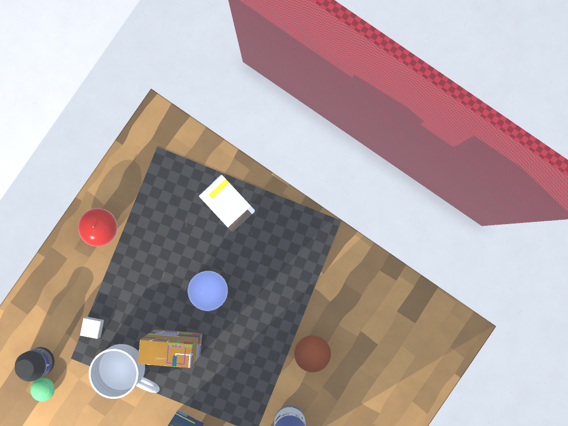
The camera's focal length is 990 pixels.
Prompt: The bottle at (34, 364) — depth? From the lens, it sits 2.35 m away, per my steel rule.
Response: 2.35 m

